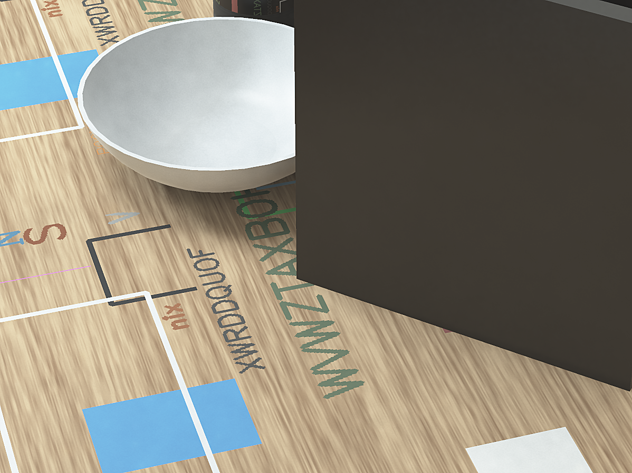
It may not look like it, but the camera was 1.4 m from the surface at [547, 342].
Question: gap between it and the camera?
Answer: 1.4 m

